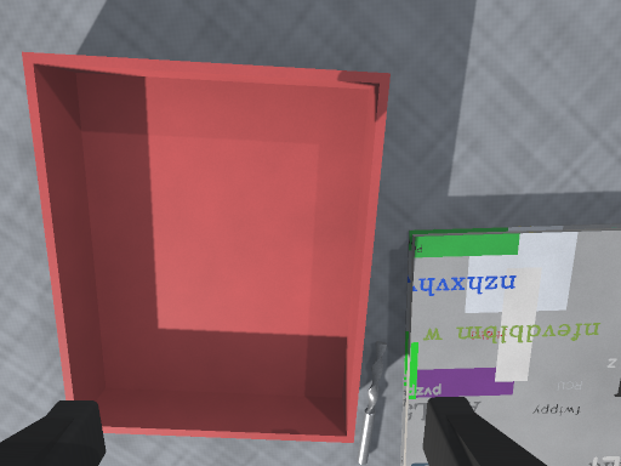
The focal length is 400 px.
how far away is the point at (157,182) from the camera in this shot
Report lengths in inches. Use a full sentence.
The distance from the camera to the point at (157,182) is 7.1 inches.

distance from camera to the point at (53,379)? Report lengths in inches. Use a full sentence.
Seen from the camera, the point at (53,379) lies at a depth of 8.2 inches.

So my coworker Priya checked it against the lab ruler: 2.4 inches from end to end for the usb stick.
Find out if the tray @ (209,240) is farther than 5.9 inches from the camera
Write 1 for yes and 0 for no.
1

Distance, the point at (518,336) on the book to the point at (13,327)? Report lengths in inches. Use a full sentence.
The vector from the point at (518,336) on the book to the point at (13,327) has a length of 9.8 inches.

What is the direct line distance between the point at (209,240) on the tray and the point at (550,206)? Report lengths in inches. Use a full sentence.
As the crow flies, the point at (209,240) on the tray to the point at (550,206) is 6.3 inches.

